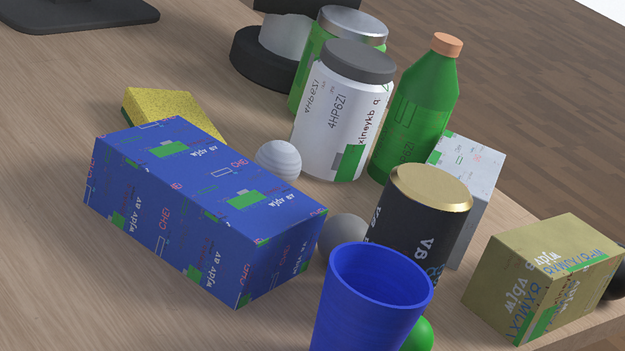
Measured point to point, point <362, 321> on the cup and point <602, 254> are 29.3 centimetres apart.
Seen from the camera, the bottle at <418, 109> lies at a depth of 88 centimetres.
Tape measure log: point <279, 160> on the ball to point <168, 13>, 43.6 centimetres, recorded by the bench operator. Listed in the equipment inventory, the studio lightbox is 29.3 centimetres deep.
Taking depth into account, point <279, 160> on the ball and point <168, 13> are 43.6 centimetres apart.
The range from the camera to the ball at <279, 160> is 82.1 centimetres.
